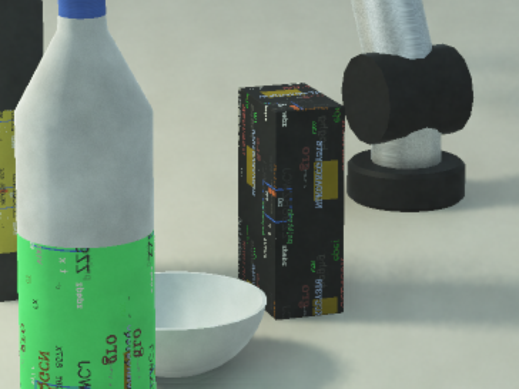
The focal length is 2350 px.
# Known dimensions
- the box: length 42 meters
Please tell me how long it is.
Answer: That 42 meters doesn't fit this picture. I'd estimate 0.18 meters.
